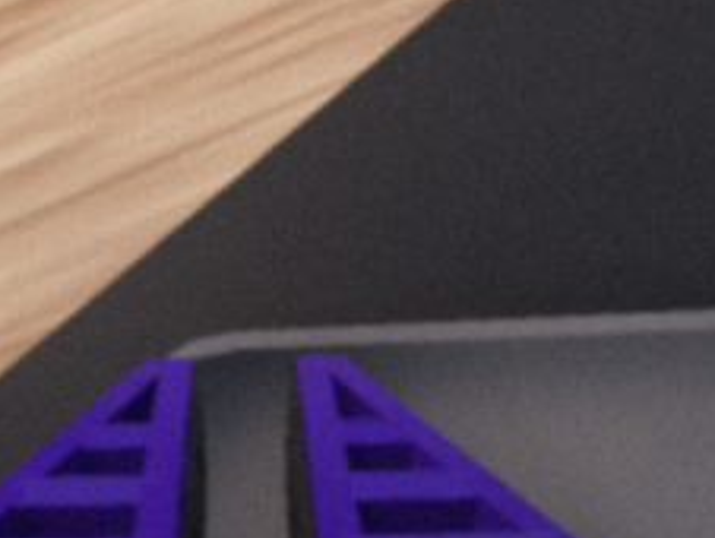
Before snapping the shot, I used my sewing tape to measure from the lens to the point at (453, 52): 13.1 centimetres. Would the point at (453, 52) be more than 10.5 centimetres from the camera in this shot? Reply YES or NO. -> YES
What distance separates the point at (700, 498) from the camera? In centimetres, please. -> About 12.2 centimetres
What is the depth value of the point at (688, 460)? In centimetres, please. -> About 12.3 centimetres
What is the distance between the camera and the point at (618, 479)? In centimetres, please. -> About 12.2 centimetres
